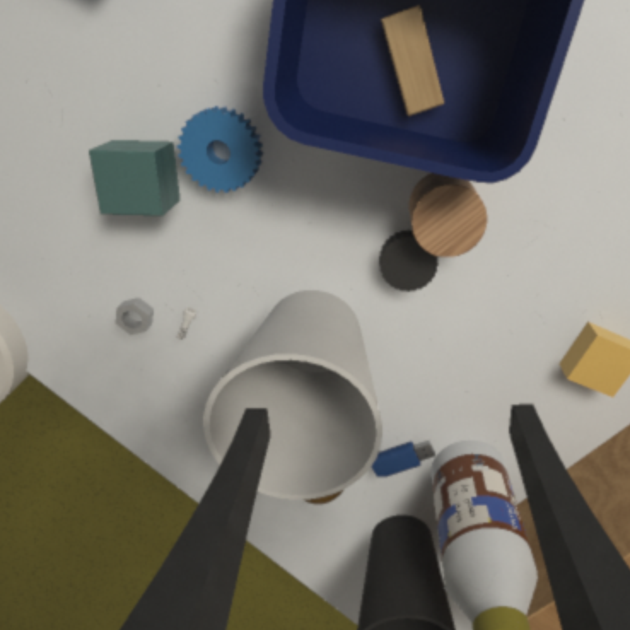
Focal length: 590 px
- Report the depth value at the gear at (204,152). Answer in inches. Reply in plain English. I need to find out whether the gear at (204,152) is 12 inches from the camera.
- It's about 12.6 inches away.
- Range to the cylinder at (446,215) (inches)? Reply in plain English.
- I'd estimate 11.9 inches.
